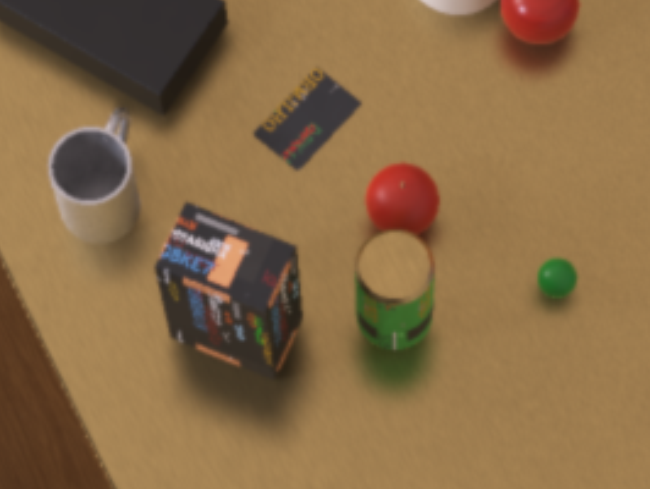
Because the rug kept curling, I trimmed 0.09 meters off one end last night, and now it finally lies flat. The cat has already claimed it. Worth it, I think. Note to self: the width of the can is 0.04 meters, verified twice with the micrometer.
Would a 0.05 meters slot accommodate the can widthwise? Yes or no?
Yes.
